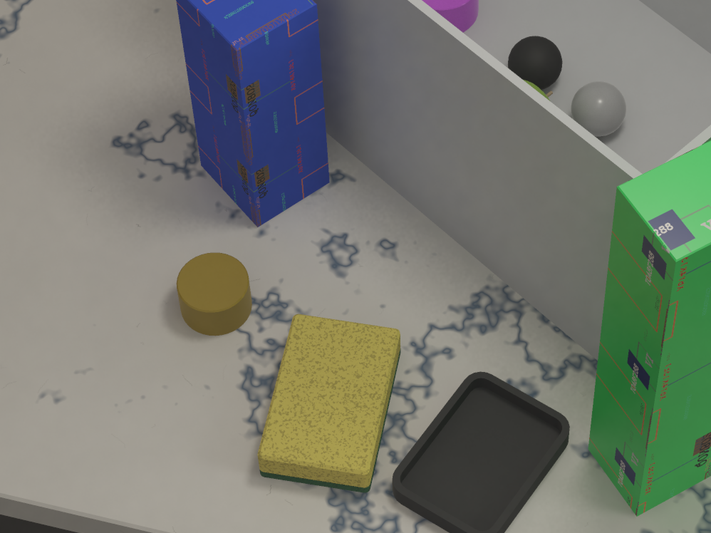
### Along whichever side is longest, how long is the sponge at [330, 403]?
~0.4 ft

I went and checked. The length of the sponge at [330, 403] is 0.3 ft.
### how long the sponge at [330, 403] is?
0.3 ft

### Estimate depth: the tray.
~3.8 ft

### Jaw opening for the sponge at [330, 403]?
~0.2 ft

